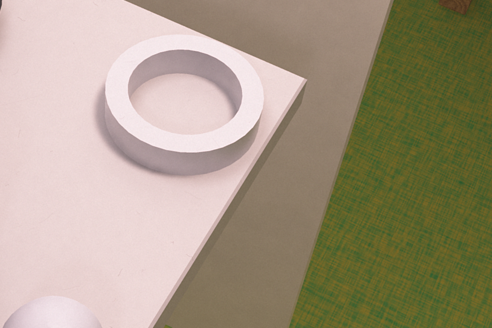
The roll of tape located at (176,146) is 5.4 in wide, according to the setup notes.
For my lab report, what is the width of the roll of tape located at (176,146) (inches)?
5.4 in

